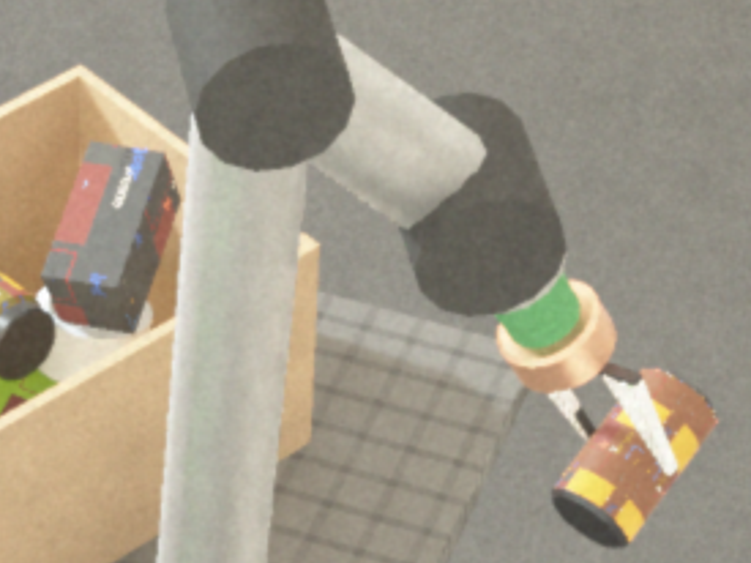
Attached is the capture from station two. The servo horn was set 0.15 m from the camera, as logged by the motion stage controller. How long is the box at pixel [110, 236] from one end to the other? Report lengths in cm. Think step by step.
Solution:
Distance from the camera ≈ 279.9 cm
Endpoints: (81, 325), (141, 152)
Size in the image = √((141 - 81)² + (325 - 152)²) = 183 px
Focal length ≈ 3500 px
True size = distance from the camera × size in the image / focal length = 279.9 × 183 / 3500 = 14.6 cm
